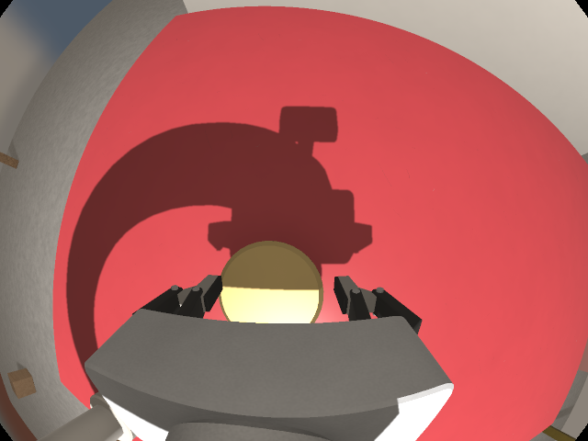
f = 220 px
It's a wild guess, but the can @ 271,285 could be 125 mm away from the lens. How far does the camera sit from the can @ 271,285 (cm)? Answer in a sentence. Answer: Its depth is about 16.4 centimeters.
